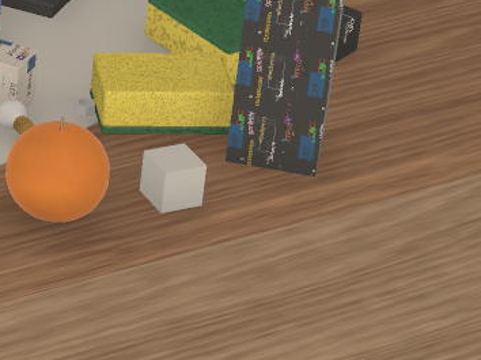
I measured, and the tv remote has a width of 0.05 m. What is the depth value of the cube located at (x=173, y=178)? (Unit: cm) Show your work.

True size ~ 5.3 cm
Edge pixels: (140, 184), (206, 172)
Size in the image = sqrt((206 - 140)**2 + (184 - 172)**2) = 67 px
Focal length ~ 2240 px
Distance = focal length * true size / size in the image = 2240 * 5.3 / 67 = 177.2 cm
